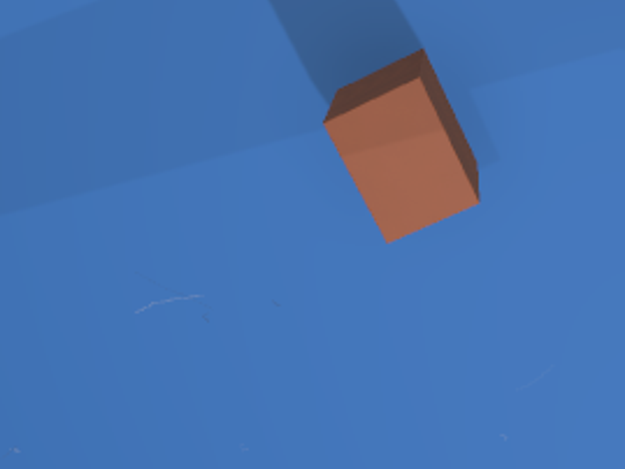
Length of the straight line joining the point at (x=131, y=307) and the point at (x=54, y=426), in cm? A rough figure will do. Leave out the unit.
9
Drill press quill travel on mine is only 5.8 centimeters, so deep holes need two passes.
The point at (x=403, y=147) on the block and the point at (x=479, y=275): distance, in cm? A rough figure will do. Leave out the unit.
10
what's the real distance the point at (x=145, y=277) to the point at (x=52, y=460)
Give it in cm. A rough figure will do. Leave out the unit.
13
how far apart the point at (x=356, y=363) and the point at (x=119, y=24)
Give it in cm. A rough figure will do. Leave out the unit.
20
